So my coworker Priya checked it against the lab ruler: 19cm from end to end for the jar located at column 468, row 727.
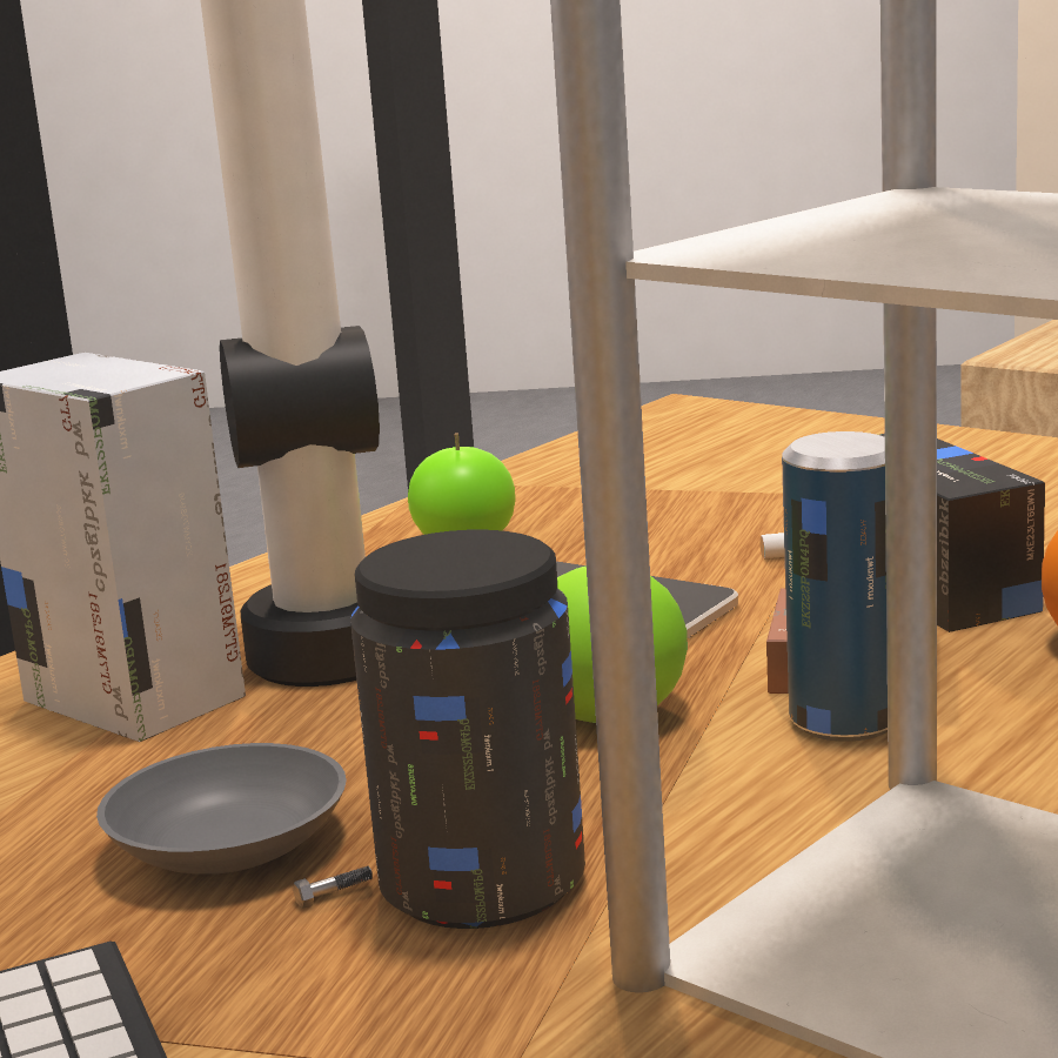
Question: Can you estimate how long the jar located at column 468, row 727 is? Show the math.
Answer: True span ≈ 19.0 cm, as given
So the length is 19.0 cm.
